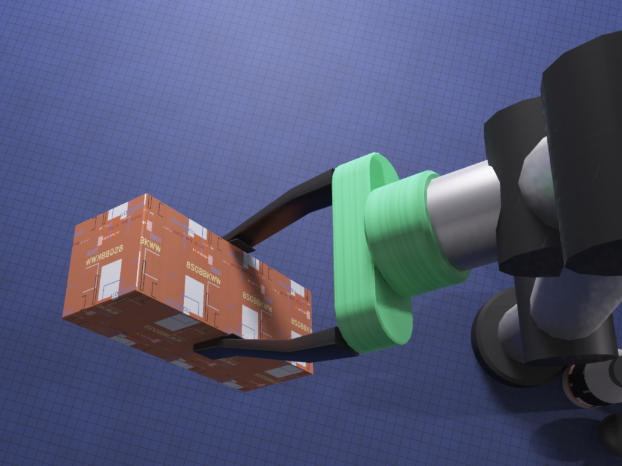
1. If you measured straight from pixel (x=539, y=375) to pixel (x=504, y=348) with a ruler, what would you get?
44 mm
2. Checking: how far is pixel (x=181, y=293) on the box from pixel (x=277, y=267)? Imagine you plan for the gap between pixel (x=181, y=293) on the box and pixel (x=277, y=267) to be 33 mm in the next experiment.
348 mm
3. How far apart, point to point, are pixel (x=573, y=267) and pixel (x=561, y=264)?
110 mm
